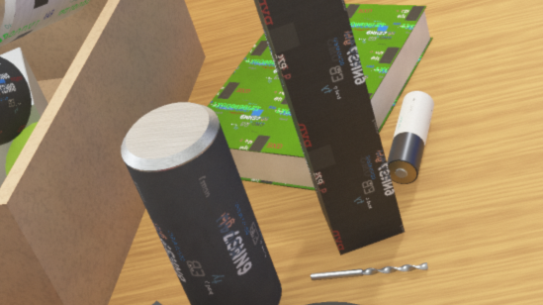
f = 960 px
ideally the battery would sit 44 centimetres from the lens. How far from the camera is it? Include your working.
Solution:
Actual size: about 2.0 cm
Edges: (394, 133), (425, 141)
Size in pixels = sqrt((425 - 394)^2 + (141 - 133)^2) = 32 px
Distance = focal length * actual size / size in pixels = 960 * 2.0 / 32 = 60.0 cm
